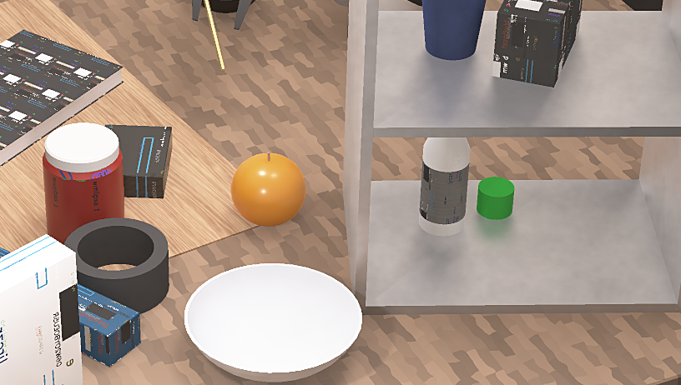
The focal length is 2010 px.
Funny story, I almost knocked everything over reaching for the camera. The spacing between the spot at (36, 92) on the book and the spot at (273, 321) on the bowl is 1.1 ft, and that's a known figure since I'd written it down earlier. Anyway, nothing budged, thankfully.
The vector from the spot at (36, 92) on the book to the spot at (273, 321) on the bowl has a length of 1.1 ft.
